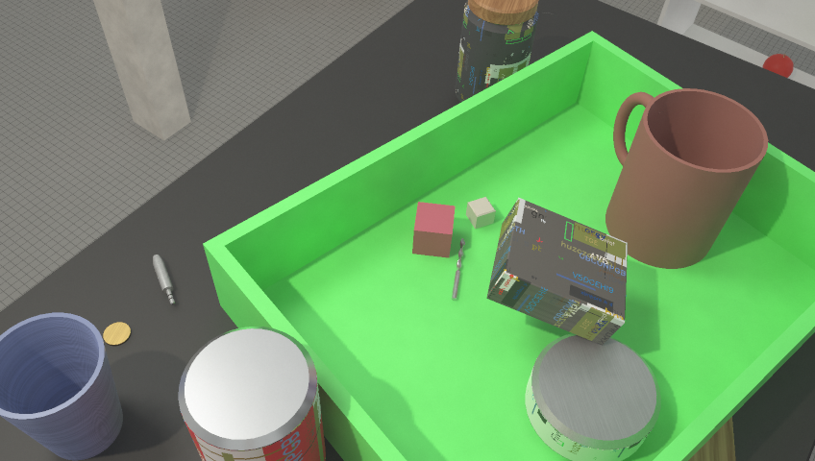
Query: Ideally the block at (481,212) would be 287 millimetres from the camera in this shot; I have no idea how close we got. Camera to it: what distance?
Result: I'd say 597 millimetres.
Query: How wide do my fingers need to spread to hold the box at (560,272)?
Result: 91 millimetres or so.
